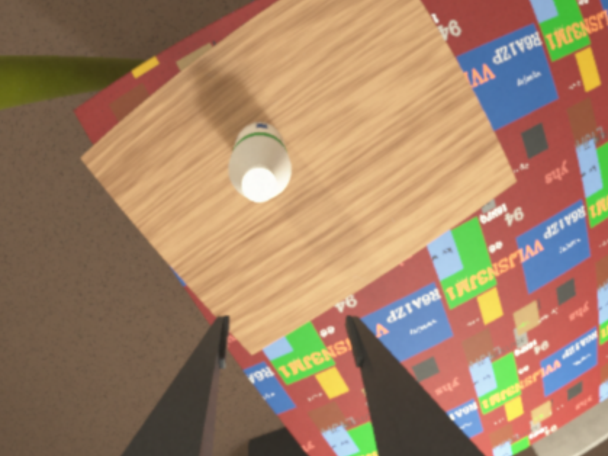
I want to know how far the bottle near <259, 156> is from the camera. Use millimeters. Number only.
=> 396
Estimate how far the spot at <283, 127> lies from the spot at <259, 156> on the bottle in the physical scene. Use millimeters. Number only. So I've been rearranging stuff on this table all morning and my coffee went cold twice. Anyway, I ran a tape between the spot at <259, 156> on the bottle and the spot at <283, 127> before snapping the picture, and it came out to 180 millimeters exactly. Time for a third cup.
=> 180
